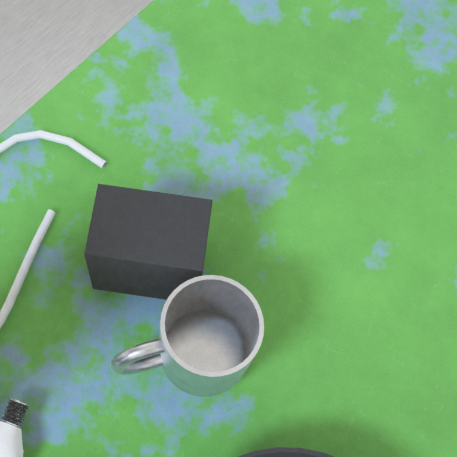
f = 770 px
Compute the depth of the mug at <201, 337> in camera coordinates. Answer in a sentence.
The distance from the camera to the mug at <201, 337> is 574 millimetres.

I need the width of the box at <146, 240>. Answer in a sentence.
Edge to edge, the box at <146, 240> spans 80 millimetres.

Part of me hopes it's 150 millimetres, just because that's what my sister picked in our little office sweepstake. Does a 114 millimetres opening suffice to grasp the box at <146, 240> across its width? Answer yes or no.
Yes

